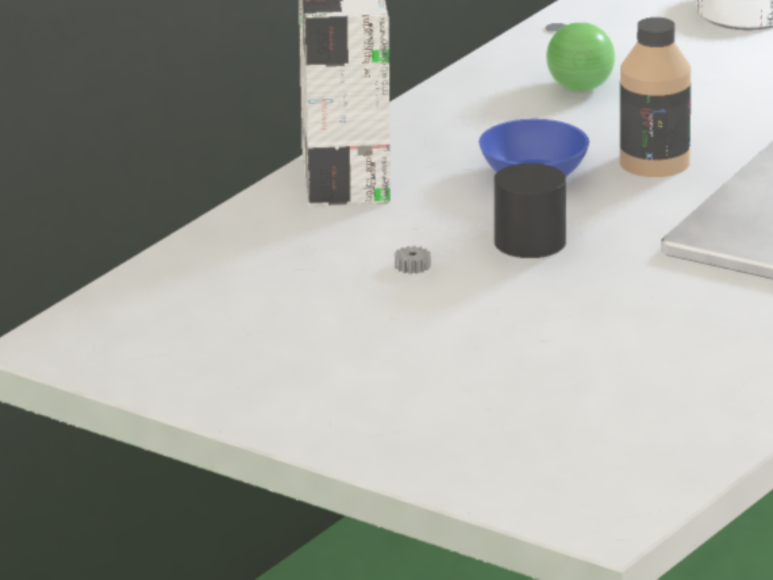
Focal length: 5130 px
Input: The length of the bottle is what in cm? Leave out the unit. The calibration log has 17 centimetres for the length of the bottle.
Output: 17
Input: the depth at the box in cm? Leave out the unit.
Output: 531
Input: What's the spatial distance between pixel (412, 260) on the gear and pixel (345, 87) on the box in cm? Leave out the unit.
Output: 21
